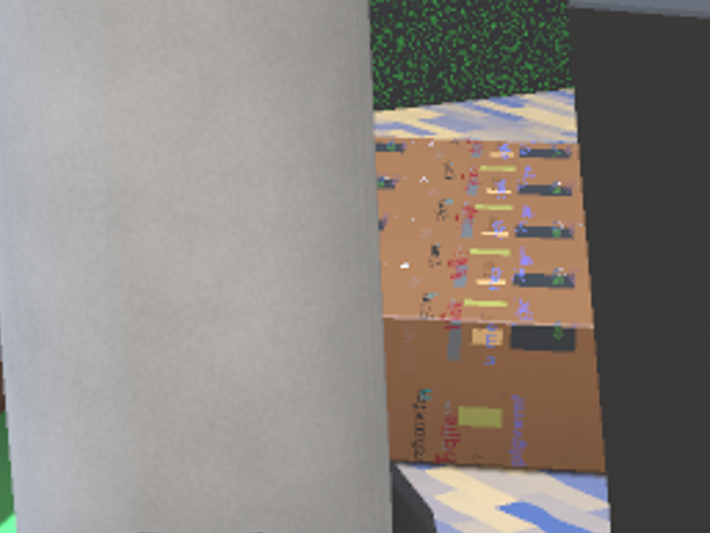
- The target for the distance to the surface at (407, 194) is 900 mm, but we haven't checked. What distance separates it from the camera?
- About 1016 mm
